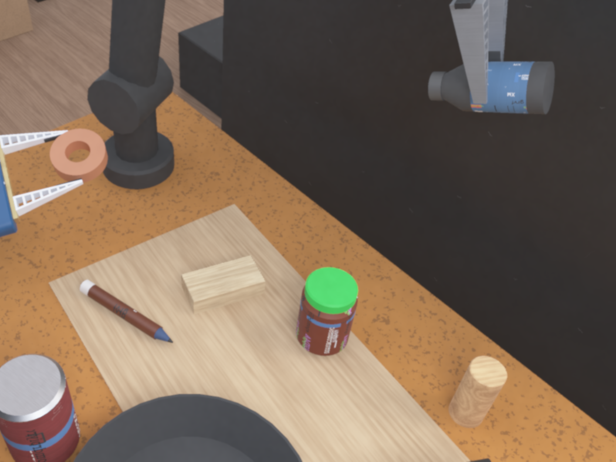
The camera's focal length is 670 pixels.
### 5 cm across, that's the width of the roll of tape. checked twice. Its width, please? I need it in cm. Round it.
5

